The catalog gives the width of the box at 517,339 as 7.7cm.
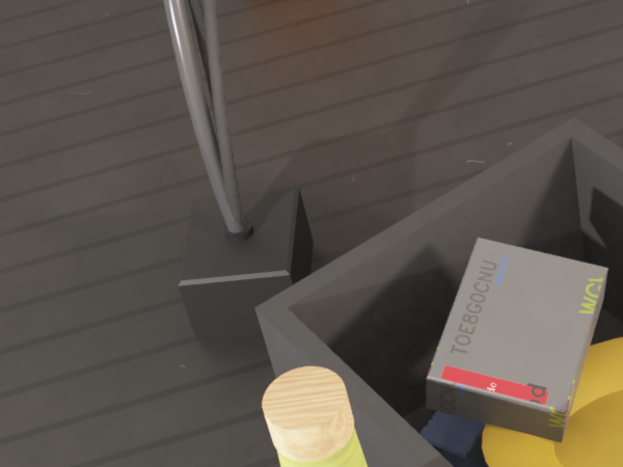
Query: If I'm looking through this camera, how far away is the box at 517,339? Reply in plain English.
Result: The depth of the box at 517,339 is 86.6cm.
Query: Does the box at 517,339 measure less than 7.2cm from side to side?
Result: No.
